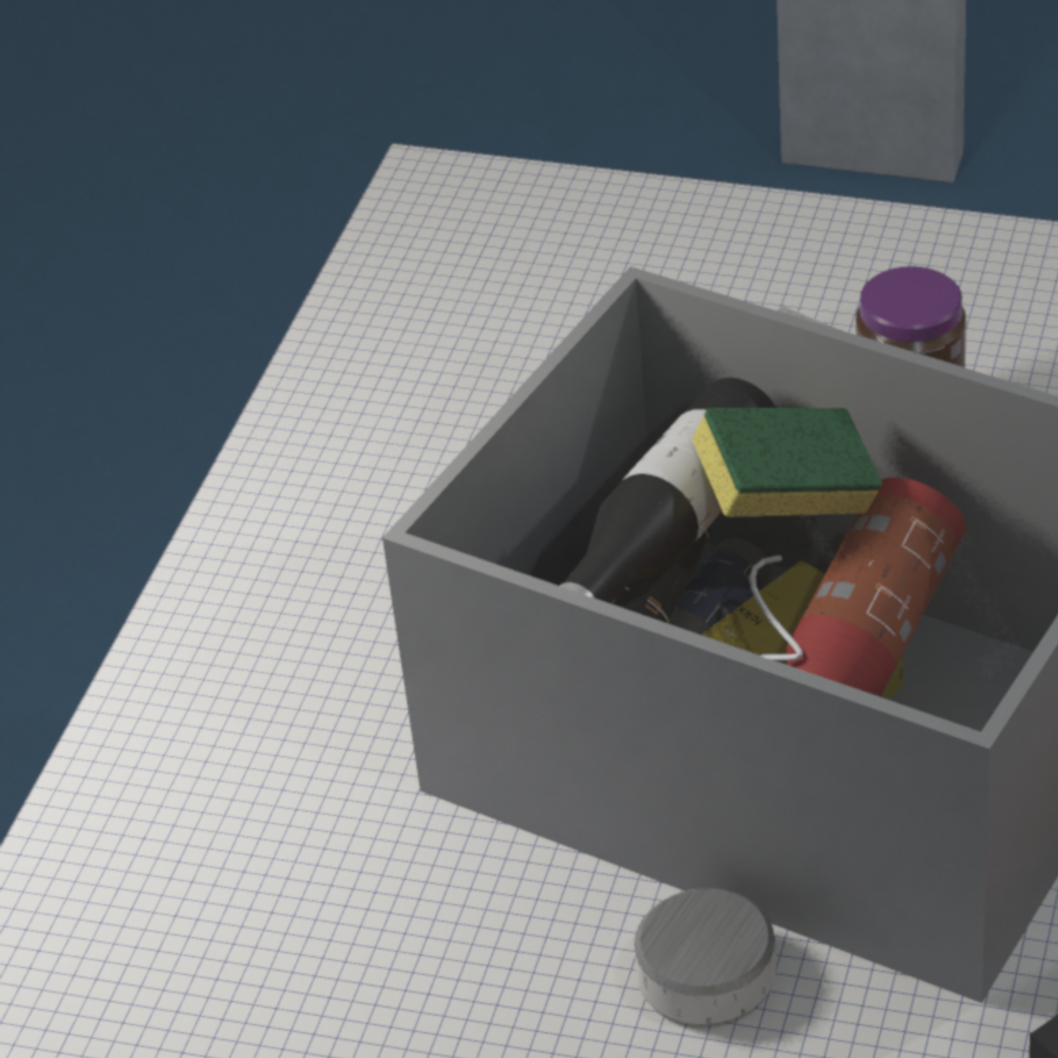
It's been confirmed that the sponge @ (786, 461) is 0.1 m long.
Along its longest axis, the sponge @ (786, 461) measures 0.1 m.
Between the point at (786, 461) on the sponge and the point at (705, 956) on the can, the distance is 0.3 m.
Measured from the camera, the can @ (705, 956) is 1.7 m away.
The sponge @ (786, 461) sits 1.8 m from the camera.
